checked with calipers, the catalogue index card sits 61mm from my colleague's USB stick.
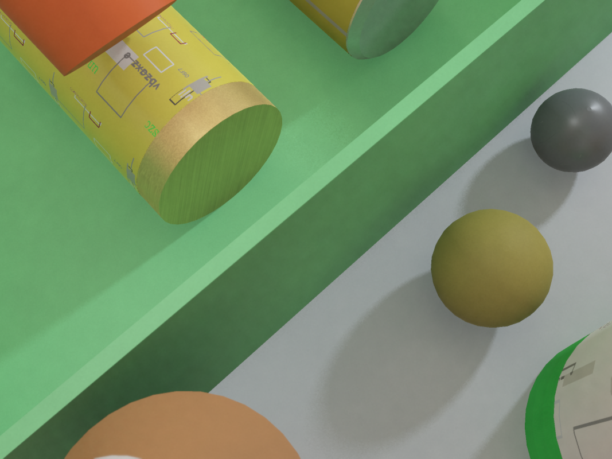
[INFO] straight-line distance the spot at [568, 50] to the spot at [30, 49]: 246mm.
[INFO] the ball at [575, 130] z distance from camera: 318mm.
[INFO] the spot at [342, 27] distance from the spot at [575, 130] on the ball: 116mm.
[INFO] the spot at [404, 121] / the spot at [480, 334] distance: 135mm.
